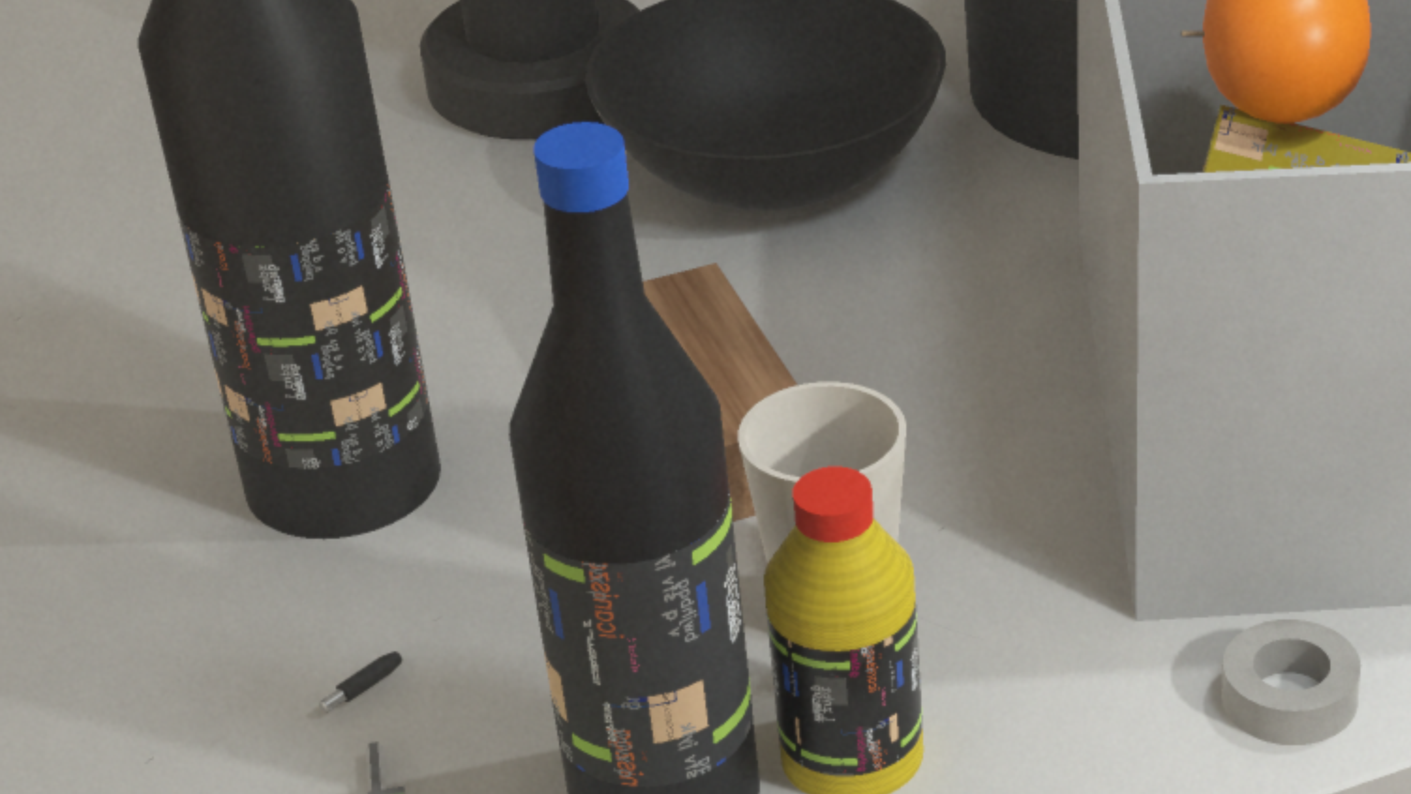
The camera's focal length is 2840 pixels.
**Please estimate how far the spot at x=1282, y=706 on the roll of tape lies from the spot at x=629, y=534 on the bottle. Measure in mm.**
288 mm

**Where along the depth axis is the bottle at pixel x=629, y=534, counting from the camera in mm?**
1009 mm

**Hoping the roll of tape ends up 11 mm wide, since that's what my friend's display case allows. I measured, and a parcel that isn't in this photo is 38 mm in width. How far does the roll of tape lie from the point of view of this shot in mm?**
1149 mm

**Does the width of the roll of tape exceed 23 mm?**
yes

